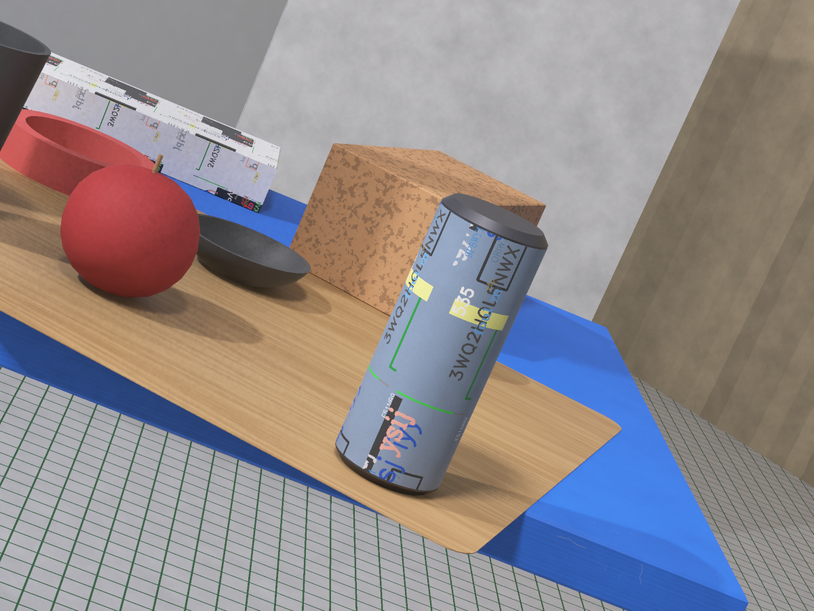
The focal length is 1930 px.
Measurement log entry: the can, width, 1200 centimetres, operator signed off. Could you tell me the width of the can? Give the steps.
1200 centimetres can't be right, so I'll go by the picture.
Distance from the camera ≈ 88.1 cm
Opposite edges: (387, 322), (491, 369)
Span in pixels = √((491 − 387)² + (369 − 322)²) = 114 px
Physical span = distance from the camera × span in pixels ÷ focal length = 88.1 × 114 ÷ 1930 = 5.2 cm
